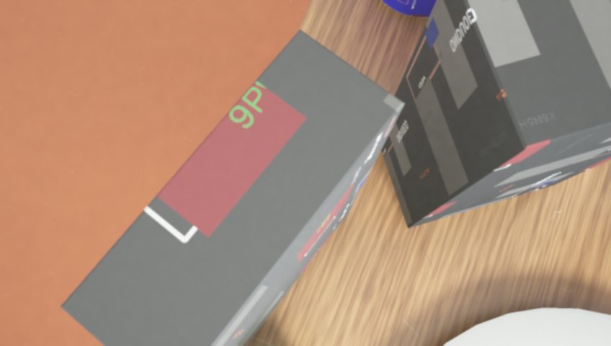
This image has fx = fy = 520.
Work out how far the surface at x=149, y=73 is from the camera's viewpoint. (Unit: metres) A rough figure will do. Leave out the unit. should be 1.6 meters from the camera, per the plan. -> 1.32
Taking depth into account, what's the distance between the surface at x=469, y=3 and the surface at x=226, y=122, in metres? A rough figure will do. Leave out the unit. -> 0.08
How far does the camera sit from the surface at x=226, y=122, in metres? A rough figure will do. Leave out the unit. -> 0.14
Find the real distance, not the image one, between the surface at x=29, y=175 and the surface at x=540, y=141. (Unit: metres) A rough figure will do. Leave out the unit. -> 1.33
